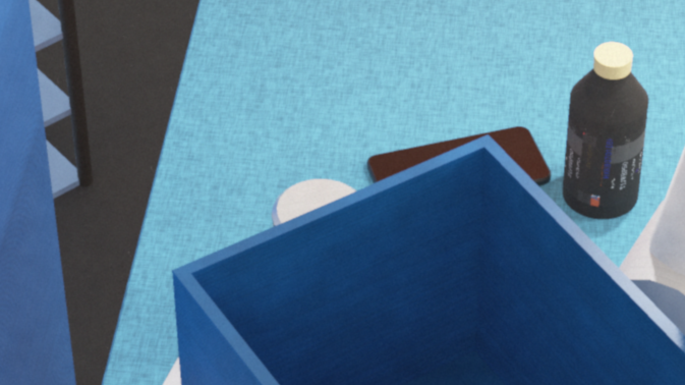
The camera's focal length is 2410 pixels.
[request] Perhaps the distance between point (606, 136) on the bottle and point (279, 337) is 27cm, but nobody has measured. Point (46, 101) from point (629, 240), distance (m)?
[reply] 1.38
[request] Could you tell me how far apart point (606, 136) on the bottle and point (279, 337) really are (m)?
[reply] 0.35
